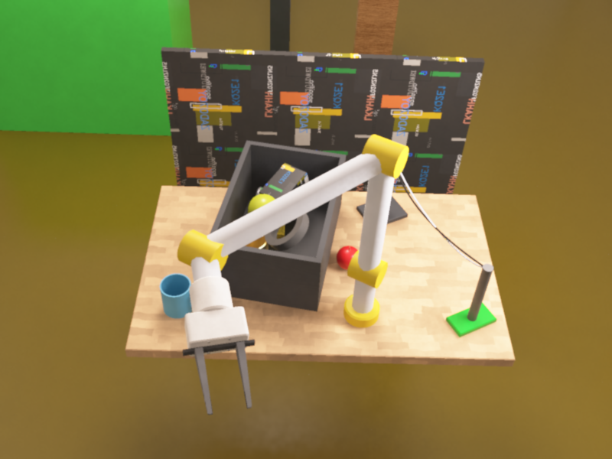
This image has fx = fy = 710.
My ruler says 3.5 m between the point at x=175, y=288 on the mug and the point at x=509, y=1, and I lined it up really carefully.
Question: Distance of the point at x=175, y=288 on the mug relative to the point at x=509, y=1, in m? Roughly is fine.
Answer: 3.5 m

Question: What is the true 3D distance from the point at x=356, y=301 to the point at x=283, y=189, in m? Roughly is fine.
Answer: 0.4 m

